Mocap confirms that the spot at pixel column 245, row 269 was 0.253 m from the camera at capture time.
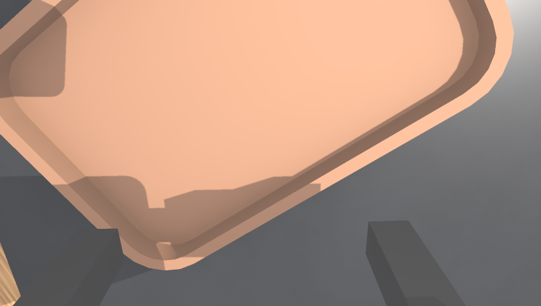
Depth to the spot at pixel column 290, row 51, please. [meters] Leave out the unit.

0.191

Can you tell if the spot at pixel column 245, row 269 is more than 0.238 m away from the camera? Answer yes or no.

yes

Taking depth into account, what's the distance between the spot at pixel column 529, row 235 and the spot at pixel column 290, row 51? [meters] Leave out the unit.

0.201

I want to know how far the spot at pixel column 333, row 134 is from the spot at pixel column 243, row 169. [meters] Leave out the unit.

0.058

